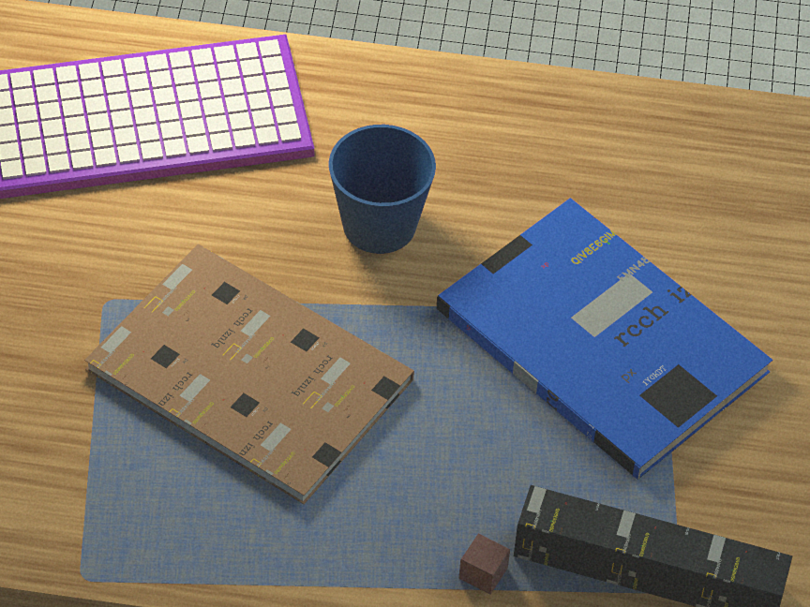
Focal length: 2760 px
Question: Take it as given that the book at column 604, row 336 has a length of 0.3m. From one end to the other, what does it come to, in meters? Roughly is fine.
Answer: 0.3

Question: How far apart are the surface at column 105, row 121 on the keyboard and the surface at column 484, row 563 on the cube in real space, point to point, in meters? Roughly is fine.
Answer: 0.7

